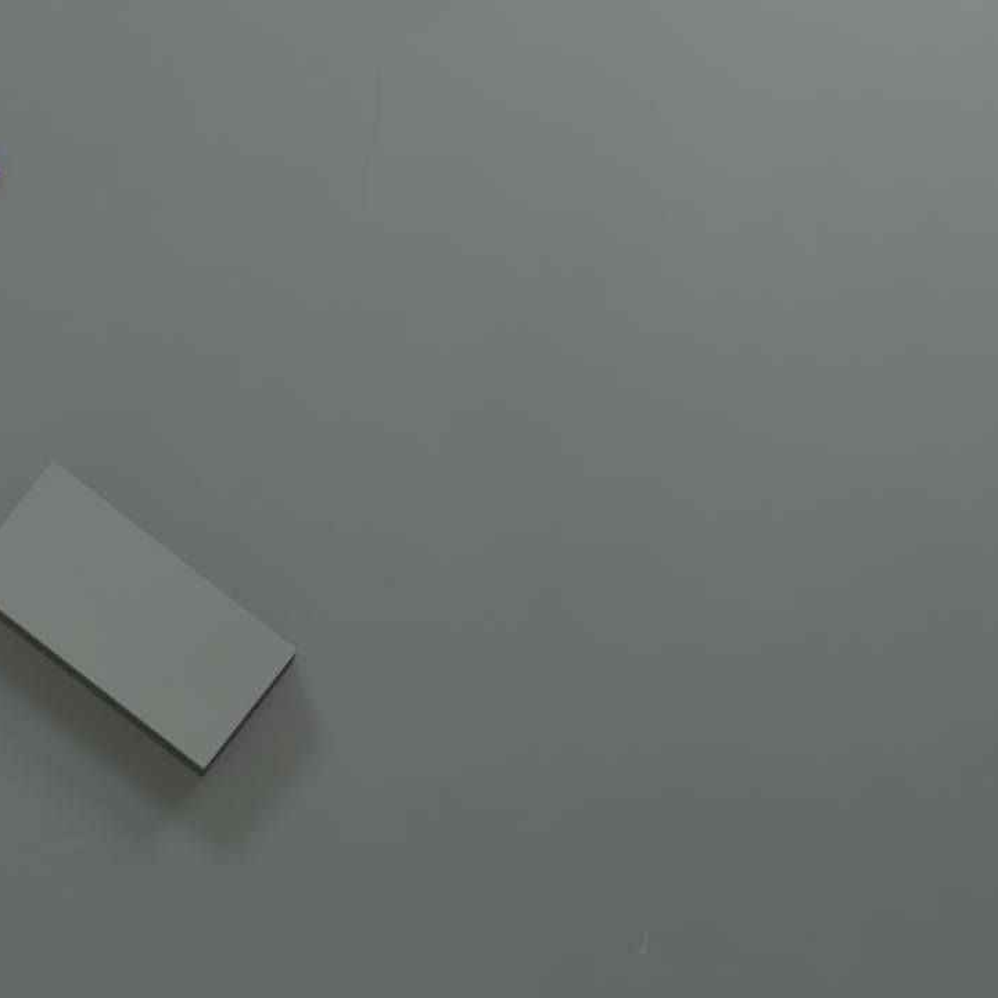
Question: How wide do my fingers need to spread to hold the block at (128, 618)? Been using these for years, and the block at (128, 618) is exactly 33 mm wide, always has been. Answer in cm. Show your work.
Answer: Actual span ≈ 3.3 cm, as given
So the width is 3.3 cm.
